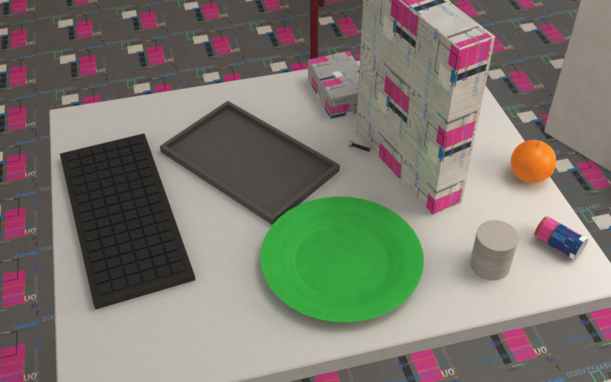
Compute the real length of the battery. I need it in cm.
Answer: The span of the battery along its longest direction is 6.5 centimetres.
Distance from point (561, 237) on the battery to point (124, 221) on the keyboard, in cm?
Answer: A string stretched from point (124, 221) on the keyboard to point (561, 237) on the battery would measure 58.7 centimetres.
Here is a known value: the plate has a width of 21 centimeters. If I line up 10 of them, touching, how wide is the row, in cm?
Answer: That comes to 210 centimetres.
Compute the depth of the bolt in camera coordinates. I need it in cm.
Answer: Measured from the camera, the bolt is 114.2 centimetres away.
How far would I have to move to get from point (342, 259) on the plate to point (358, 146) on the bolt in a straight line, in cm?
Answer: The distance from point (342, 259) on the plate to point (358, 146) on the bolt is 22.2 centimetres.
